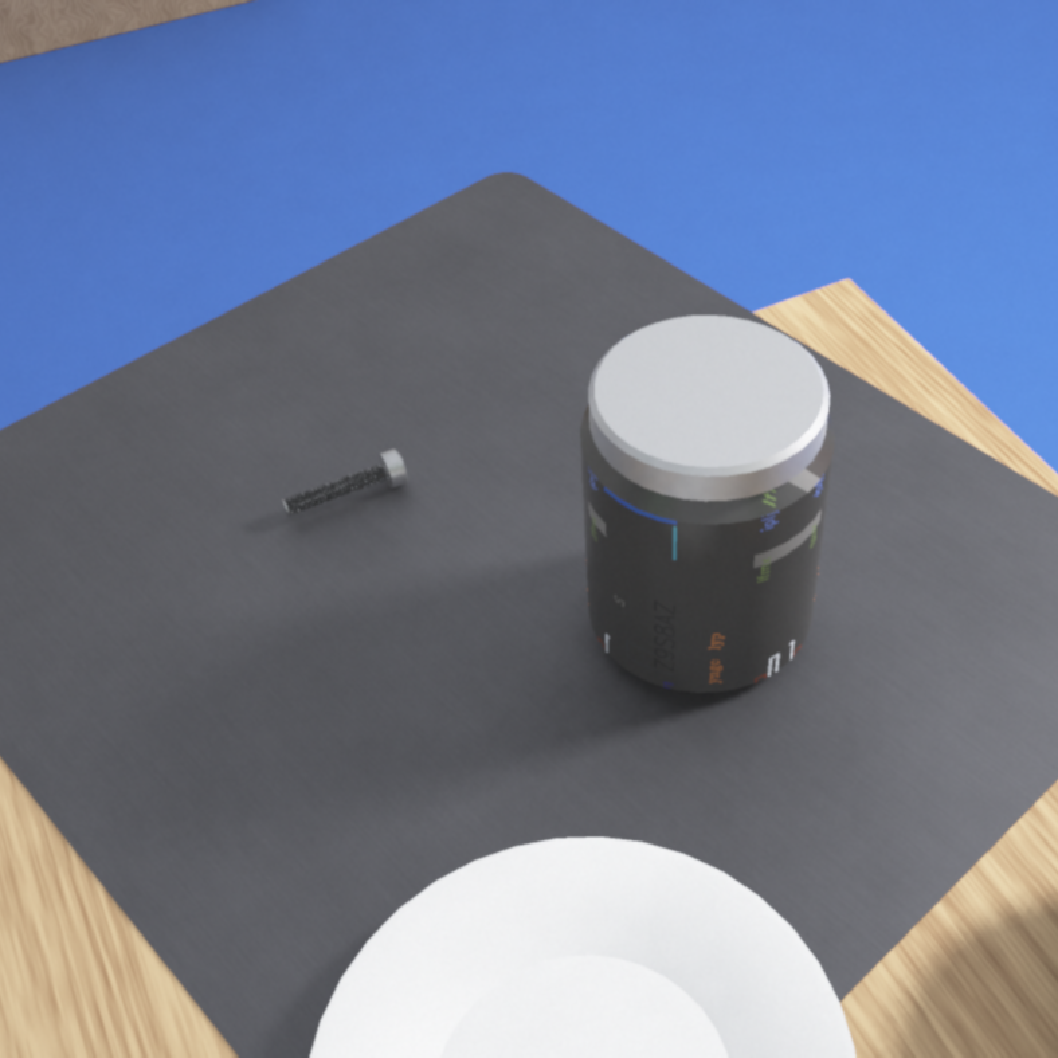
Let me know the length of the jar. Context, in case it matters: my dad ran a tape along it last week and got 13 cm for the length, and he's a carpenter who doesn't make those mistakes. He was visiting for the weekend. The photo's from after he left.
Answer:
13 cm.
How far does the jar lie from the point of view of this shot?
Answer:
44.3 cm from the camera.
